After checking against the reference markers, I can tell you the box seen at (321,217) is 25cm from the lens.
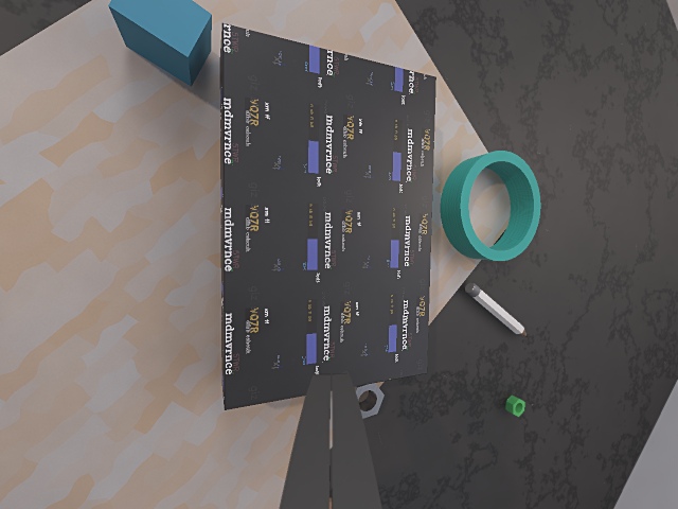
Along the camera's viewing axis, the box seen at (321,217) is 25cm out.
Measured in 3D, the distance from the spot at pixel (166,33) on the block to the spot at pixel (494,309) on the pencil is 40.6cm.
